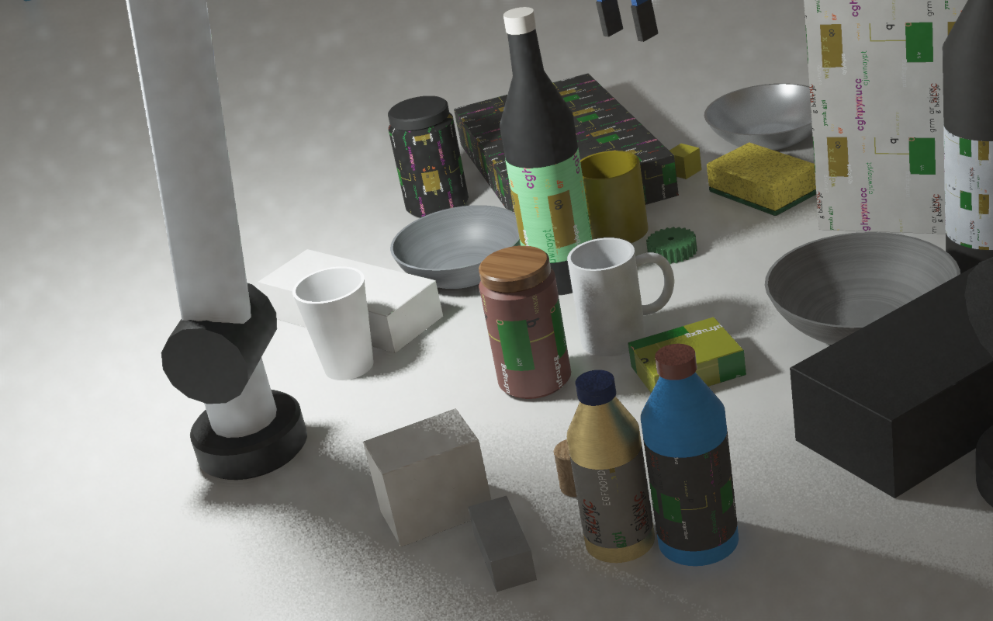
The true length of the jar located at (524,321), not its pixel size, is 144 millimeters.
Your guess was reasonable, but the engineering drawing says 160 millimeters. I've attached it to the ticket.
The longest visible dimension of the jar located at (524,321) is 160 millimeters.
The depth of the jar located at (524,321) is 1512 millimeters.
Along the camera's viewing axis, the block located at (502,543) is 1312 millimeters out.
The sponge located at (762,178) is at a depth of 1832 millimeters.
